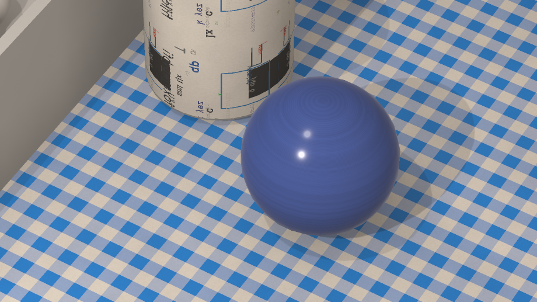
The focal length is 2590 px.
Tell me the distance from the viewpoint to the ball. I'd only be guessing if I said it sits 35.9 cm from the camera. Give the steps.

Physical span ≈ 6.6 cm
Edge pixels: (247, 124), (392, 188)
Span in the image = √((392 - 247)² + (188 - 124)²) = 158 px
Depth = focal length × physical span / span in the image = 2590 × 6.6 / 158 = 108.2 cm
